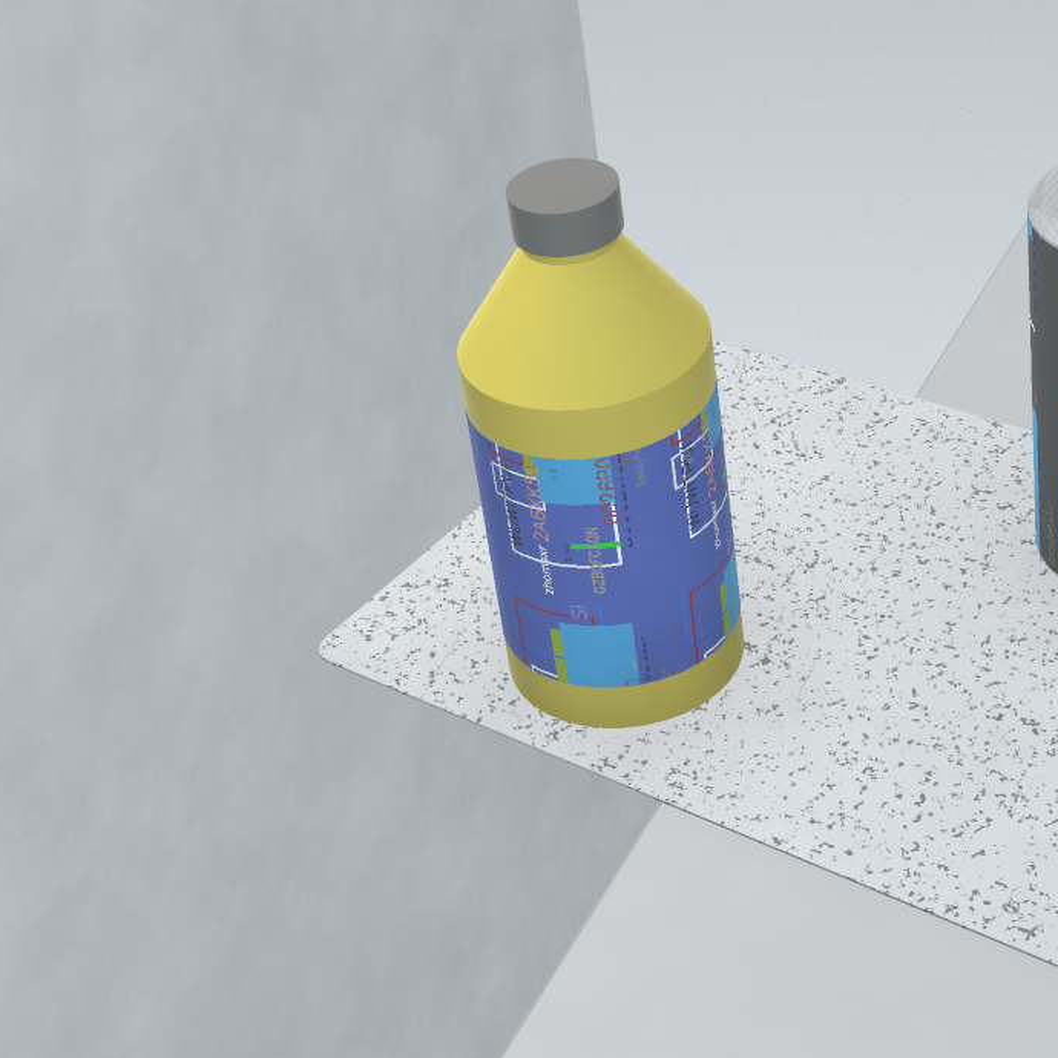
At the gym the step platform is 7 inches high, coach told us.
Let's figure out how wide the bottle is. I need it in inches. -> 2.7
